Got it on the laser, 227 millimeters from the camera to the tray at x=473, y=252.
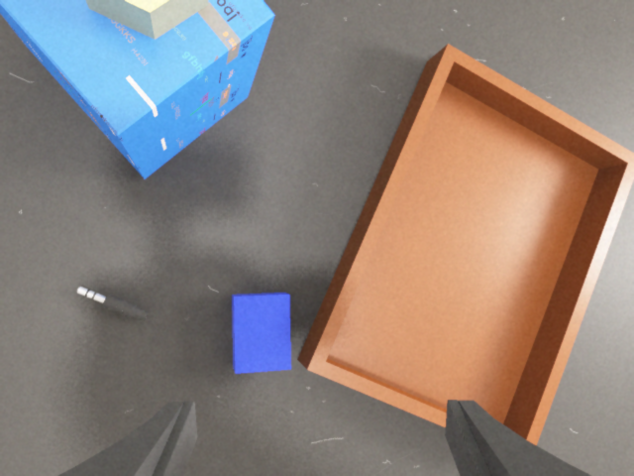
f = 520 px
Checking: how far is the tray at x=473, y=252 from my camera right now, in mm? 227 millimeters
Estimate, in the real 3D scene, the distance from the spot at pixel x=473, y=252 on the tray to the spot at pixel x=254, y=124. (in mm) ~108 millimeters
